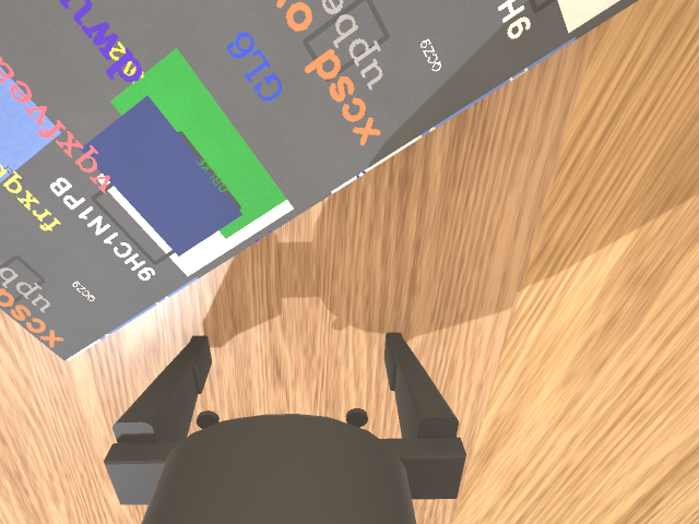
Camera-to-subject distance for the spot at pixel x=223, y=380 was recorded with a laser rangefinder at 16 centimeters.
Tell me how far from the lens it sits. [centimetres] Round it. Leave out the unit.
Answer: 16
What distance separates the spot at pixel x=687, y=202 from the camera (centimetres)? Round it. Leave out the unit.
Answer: 14
